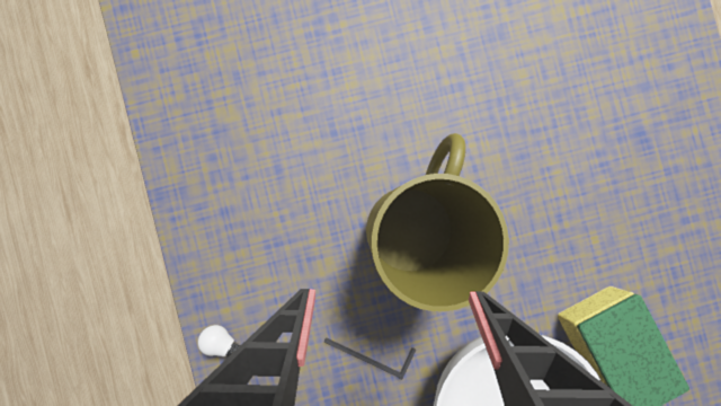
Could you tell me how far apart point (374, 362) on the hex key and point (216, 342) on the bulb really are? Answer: The segment joining point (374, 362) on the hex key and point (216, 342) on the bulb has a length of 13.7 cm.
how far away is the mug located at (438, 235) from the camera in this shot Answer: The distance from the camera to the mug located at (438, 235) is 29.9 cm.
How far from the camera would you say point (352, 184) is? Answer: The camera sees point (352, 184) at a depth of 30.3 cm.
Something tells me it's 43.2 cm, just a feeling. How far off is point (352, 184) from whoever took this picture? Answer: The depth at point (352, 184) is 30.3 cm.
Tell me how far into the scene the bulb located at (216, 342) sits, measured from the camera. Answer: The z-distance from the camera to the bulb located at (216, 342) is 27.8 cm.
